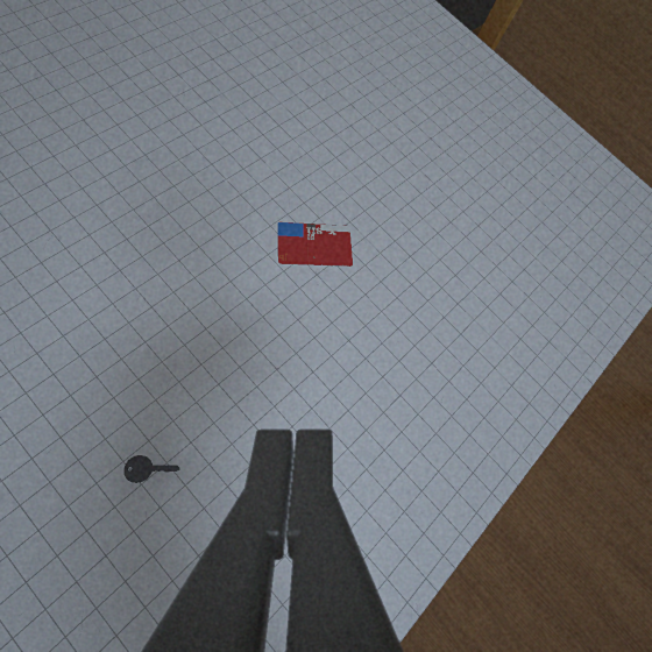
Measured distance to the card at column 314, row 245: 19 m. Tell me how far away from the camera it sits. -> About 18.9 inches, going by the photo. Is 19 m a typo?
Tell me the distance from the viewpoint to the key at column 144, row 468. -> Approx. 14.6 inches.
